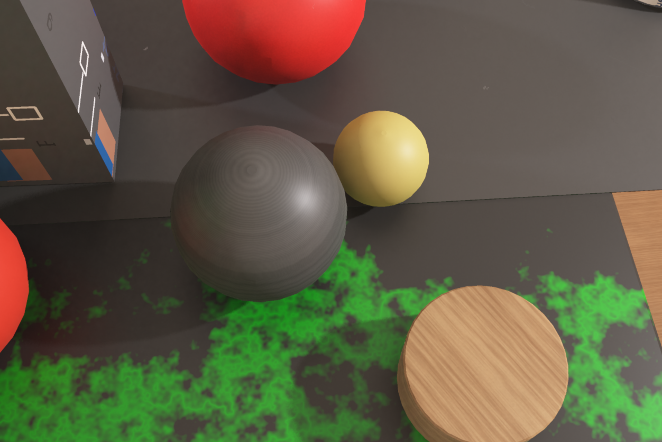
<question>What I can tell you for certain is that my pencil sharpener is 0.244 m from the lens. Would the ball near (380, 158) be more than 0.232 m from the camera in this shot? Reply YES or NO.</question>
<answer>YES</answer>
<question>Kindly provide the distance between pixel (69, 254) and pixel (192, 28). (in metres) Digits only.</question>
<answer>0.109</answer>
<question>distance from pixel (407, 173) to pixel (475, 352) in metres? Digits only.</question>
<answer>0.074</answer>
